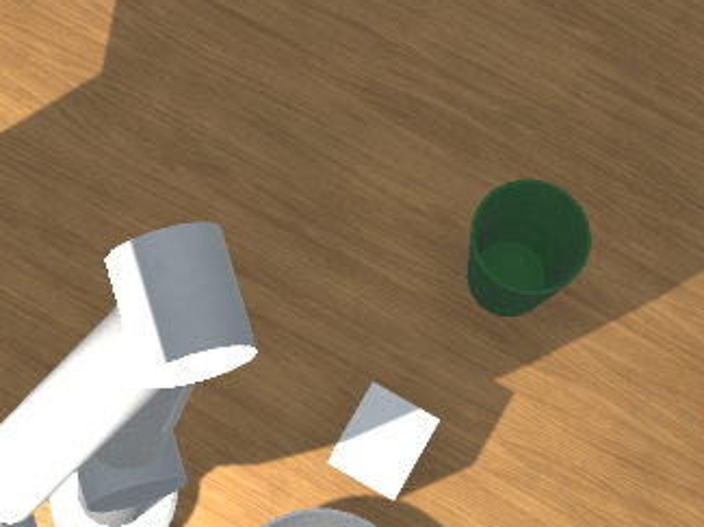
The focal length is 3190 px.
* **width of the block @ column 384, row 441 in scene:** 0.05 m
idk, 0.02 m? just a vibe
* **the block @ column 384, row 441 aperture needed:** 0.05 m
